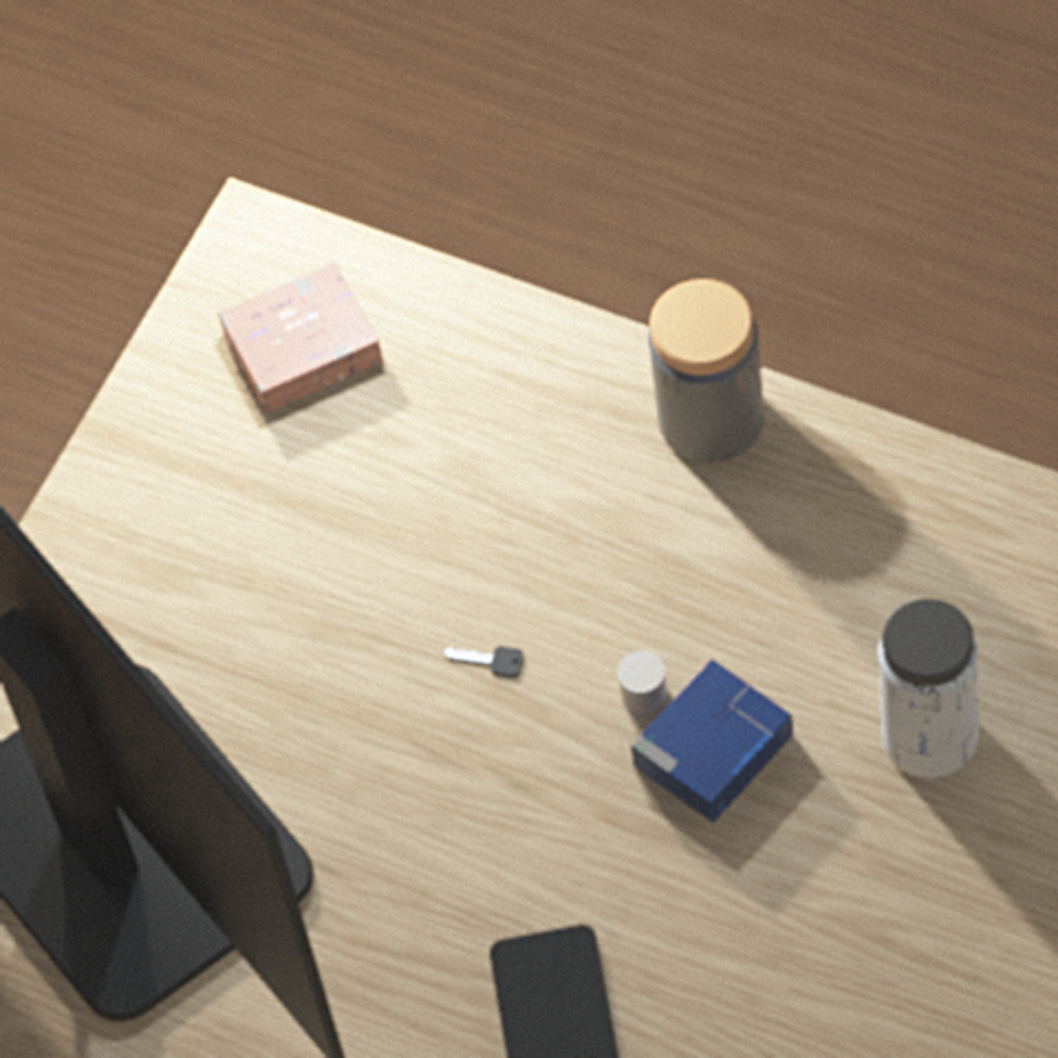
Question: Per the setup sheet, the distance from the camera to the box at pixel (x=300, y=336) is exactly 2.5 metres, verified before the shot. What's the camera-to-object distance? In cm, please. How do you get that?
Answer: Distance = 250.0 cm (as stated)
There's nothing to calculate: the depth is 250.0 cm.
